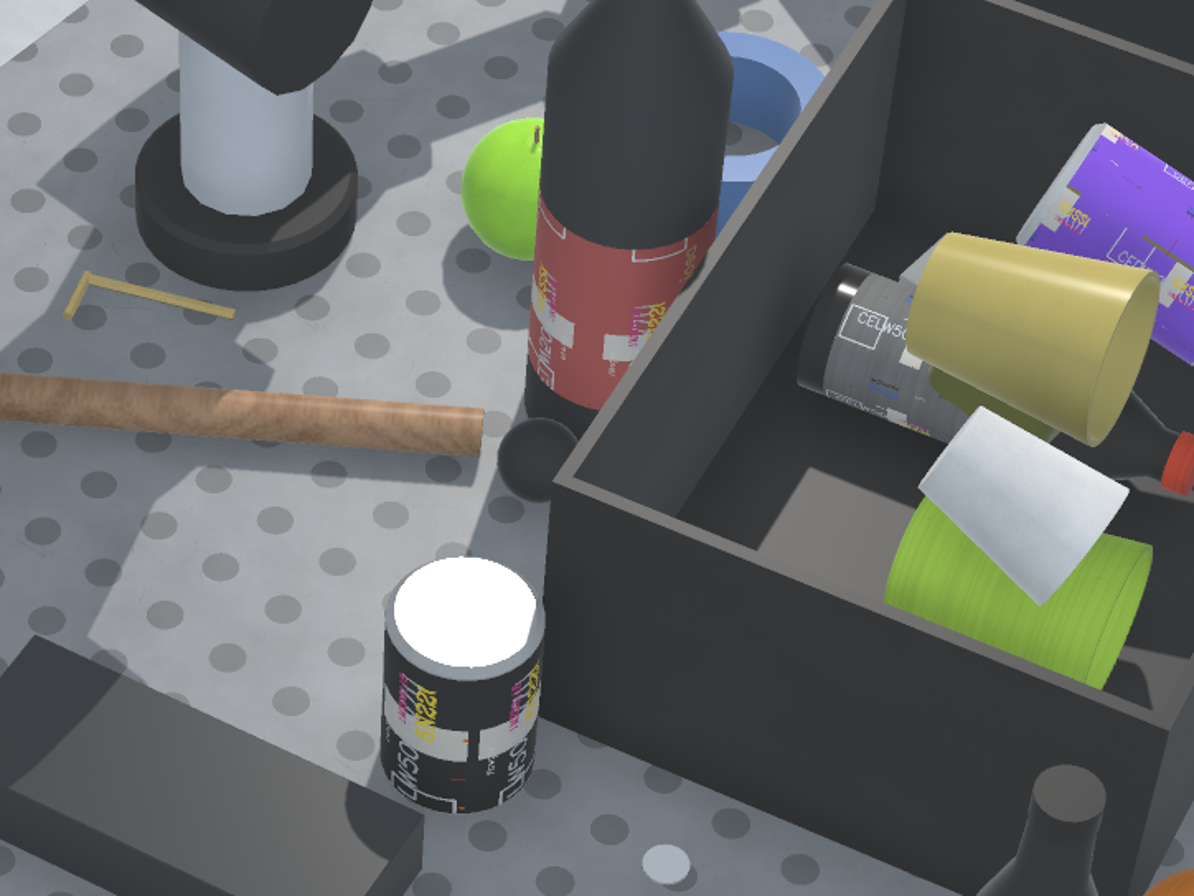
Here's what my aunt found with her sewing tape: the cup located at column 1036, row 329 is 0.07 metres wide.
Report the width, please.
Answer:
0.07 metres
